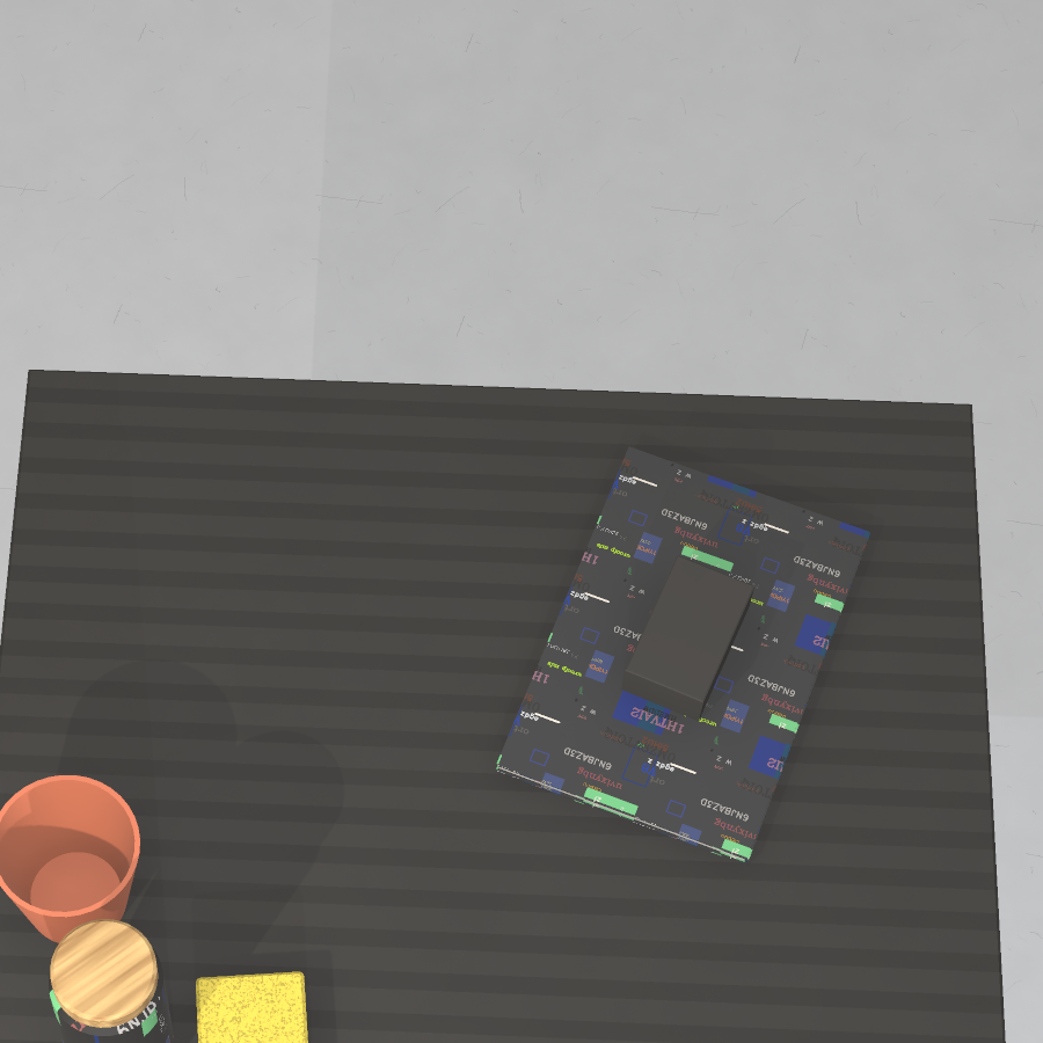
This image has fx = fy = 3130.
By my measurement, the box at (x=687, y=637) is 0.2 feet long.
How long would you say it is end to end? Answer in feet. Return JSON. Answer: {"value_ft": 0.2}
